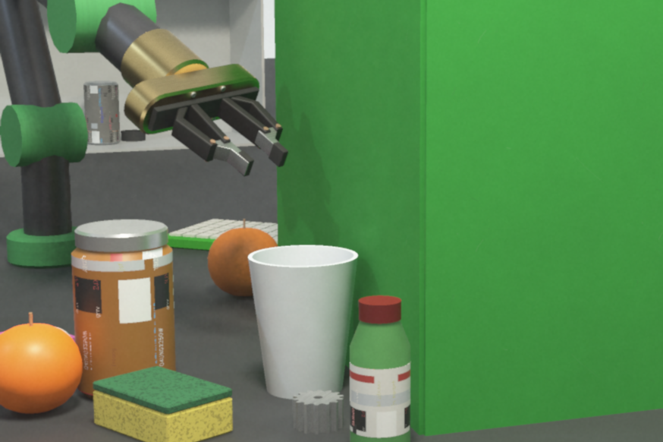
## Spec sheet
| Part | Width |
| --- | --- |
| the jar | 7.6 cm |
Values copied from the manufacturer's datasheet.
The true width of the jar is 7.6 cm.
